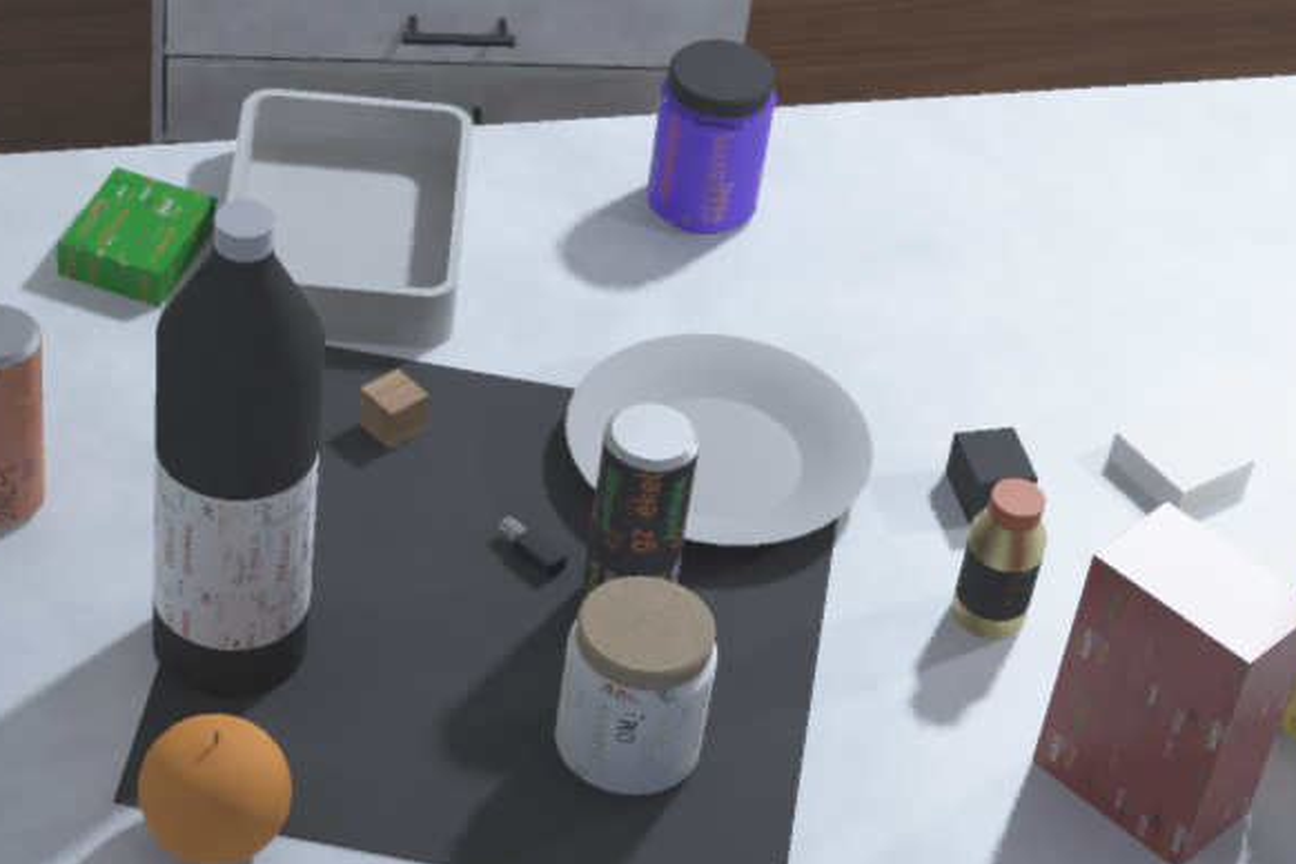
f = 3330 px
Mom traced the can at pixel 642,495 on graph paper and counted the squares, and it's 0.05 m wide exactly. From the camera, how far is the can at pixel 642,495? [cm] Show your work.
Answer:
Actual size ≈ 5.0 cm, as given
Edge pixels: (594, 497), (687, 510)
Size in the image = √((687 - 594)² + (510 - 497)²) = 94 px
Depth = focal length · actual size / size in the image = 3330 · 5.0 / 94 = 177.1 cm
